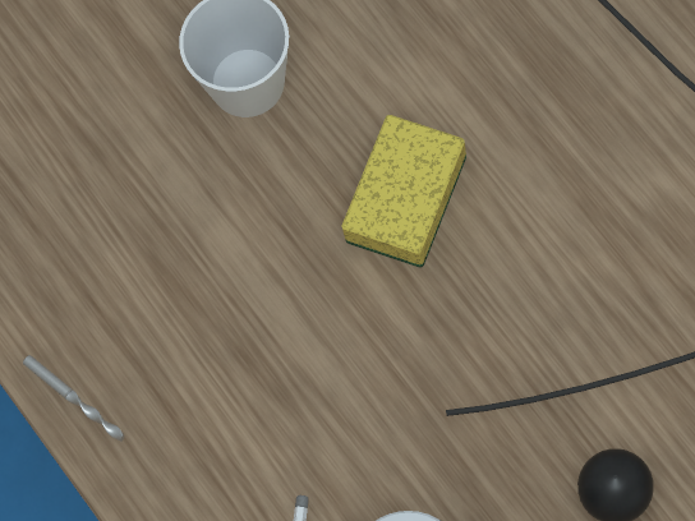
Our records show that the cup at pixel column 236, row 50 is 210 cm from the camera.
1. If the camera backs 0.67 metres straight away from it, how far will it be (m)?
2.77 metres.
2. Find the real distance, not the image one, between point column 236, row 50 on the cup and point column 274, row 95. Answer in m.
0.06 metres.
